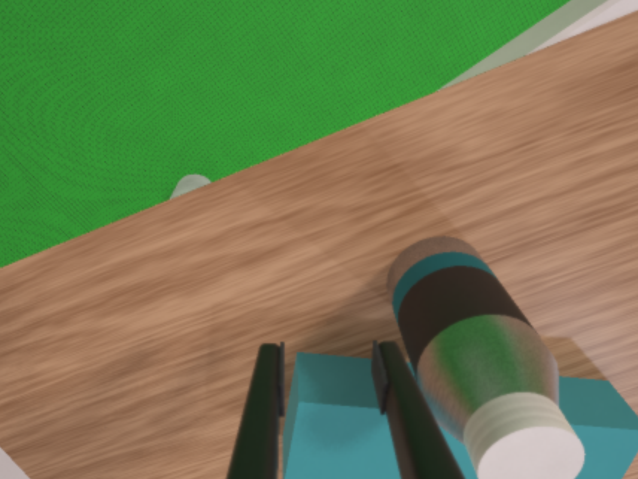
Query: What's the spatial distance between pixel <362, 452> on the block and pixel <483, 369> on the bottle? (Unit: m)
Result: 0.102
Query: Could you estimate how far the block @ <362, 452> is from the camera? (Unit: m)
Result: 0.236
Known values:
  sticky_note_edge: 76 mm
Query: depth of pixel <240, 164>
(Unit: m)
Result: 1.146
